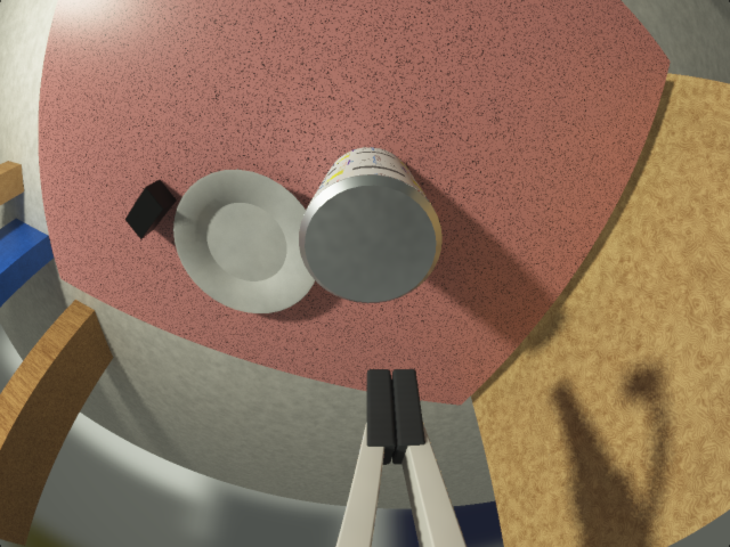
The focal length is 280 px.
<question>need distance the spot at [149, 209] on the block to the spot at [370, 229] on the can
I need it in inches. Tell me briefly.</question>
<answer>Around 8.8 in.</answer>
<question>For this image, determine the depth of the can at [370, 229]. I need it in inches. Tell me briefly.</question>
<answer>Close to 5.3 in.</answer>
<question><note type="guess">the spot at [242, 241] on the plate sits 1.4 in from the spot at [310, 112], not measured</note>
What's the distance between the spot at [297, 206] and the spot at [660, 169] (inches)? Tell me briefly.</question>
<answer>The distance is about 16.2 in.</answer>
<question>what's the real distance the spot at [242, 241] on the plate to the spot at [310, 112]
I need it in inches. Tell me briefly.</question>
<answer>They're about 5.3 in apart.</answer>
